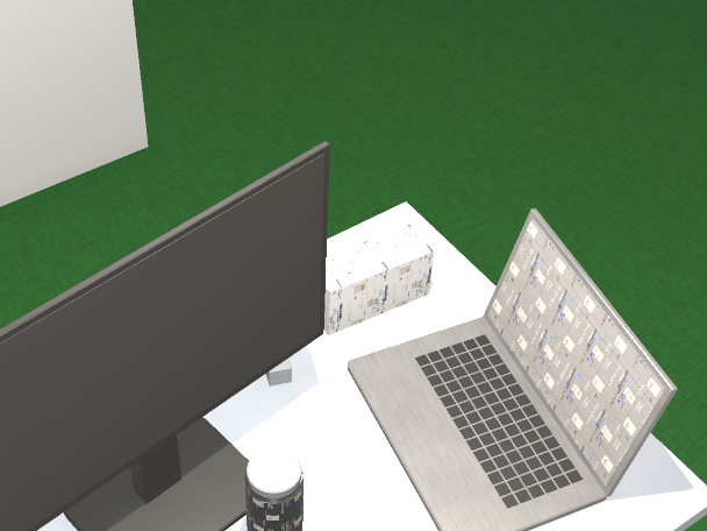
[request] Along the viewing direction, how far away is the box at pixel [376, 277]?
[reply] About 1.69 m.
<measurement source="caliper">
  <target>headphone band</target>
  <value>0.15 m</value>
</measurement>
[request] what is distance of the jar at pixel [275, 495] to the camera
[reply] About 1.39 m.
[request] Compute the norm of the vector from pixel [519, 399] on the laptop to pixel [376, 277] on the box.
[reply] About 0.26 m.
